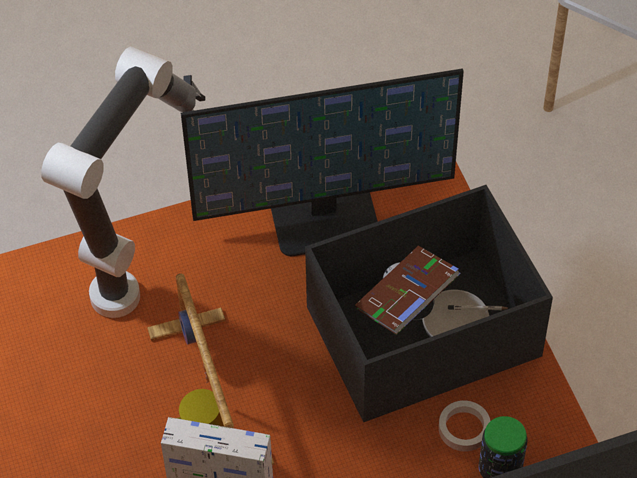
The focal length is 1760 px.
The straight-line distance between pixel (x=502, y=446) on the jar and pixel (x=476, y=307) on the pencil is 38 cm.
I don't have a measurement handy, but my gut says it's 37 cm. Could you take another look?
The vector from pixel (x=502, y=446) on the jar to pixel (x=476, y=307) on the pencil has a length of 38 cm.
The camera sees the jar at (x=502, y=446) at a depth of 333 cm.
